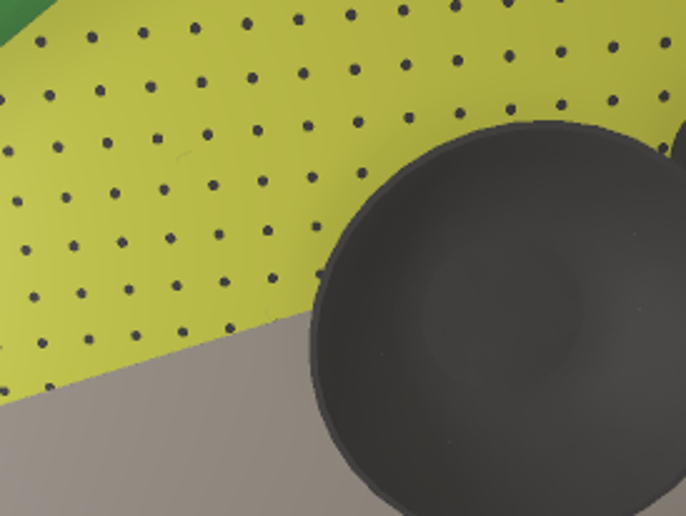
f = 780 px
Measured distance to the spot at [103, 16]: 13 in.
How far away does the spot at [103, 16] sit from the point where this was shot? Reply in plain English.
The spot at [103, 16] sits 13 in from the camera.
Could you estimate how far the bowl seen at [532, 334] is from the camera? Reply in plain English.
Seen from the camera, the bowl seen at [532, 334] lies at a depth of 14 in.
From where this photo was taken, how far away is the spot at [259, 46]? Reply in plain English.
Relative to the camera, the spot at [259, 46] sits at a depth of 13 in.
